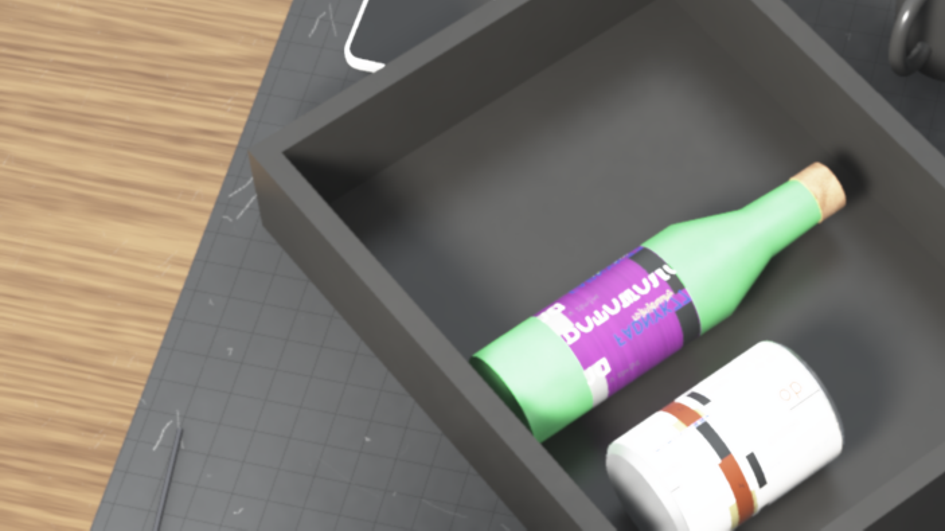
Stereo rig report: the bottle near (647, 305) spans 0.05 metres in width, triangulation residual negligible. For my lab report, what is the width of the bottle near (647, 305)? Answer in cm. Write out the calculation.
Real size = 5.0 cm (given)
So the width is 5.0 cm.
